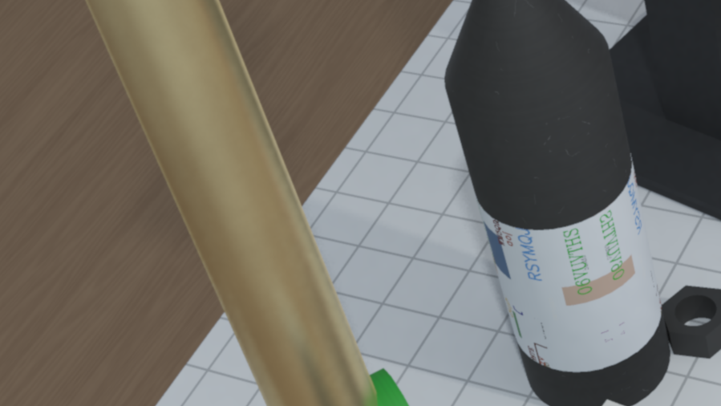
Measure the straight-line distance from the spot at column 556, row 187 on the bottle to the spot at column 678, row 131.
292 mm
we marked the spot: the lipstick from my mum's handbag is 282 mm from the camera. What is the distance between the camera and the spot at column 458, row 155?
1314 mm
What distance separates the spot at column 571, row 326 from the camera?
1064 mm
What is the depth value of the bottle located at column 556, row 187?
993 mm
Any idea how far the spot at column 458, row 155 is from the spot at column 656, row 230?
166 mm
